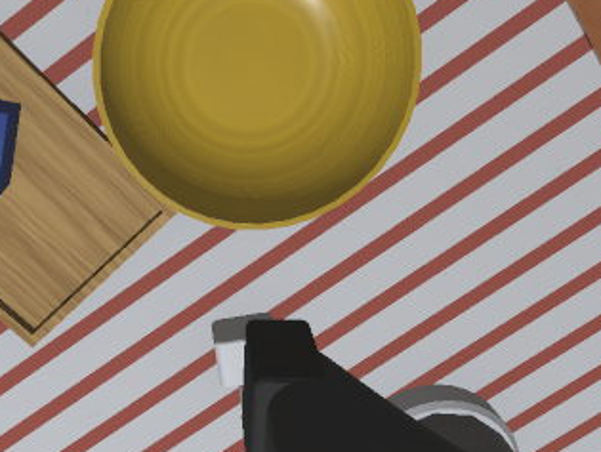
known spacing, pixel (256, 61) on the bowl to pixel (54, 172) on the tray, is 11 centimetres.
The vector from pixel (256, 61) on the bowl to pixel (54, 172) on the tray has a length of 11 centimetres.
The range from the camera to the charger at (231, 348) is 36 centimetres.
